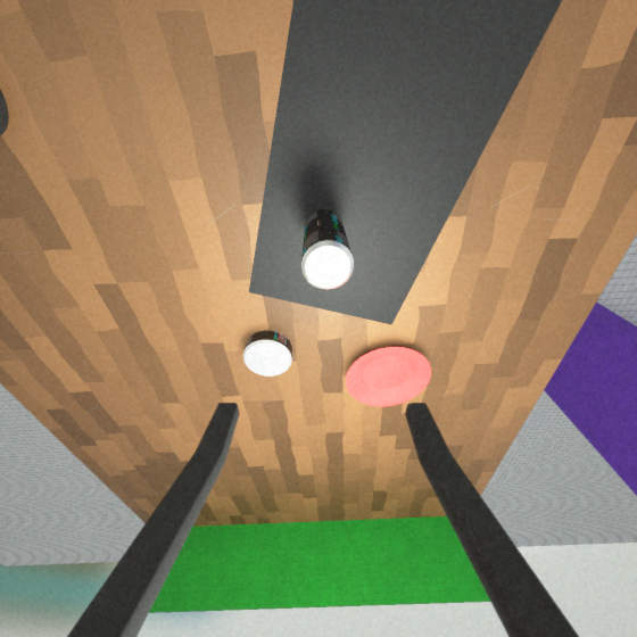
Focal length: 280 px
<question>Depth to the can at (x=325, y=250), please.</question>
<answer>It's about 26.6 cm away.</answer>
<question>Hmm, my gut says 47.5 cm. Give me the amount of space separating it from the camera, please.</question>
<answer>It's about 26.6 cm away.</answer>
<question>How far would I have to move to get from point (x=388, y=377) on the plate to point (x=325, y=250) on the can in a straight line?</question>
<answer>Around 36.4 cm, point to point.</answer>
